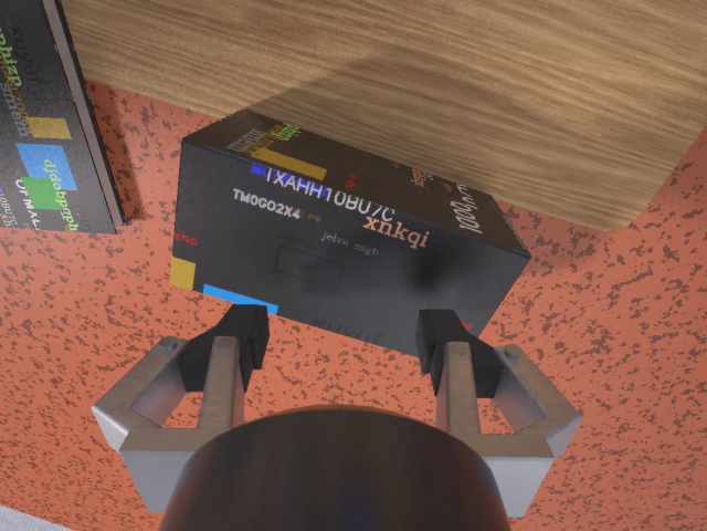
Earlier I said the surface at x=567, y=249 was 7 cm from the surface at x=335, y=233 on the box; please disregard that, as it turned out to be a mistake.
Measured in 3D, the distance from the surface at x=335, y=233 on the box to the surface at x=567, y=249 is 13 cm.
